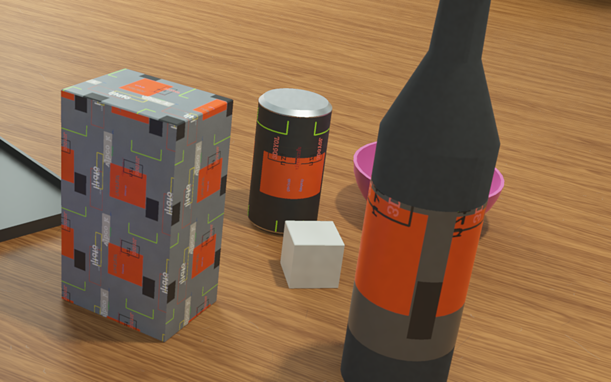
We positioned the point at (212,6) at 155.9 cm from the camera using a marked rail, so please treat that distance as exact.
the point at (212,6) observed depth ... 155.9 cm
